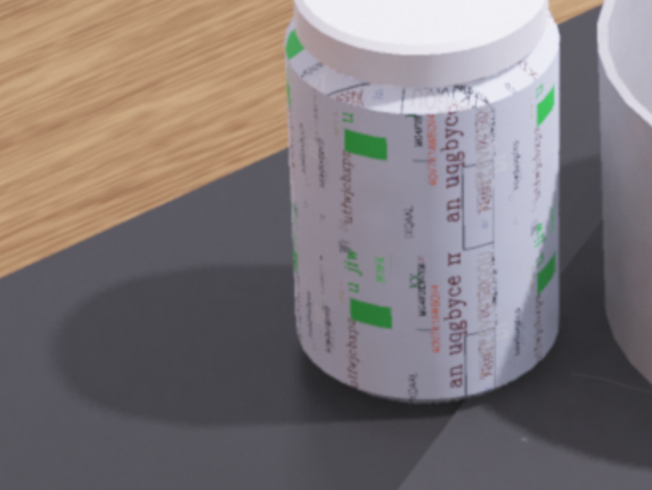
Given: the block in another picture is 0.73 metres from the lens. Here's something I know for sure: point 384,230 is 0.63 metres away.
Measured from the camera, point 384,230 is 0.63 metres away.
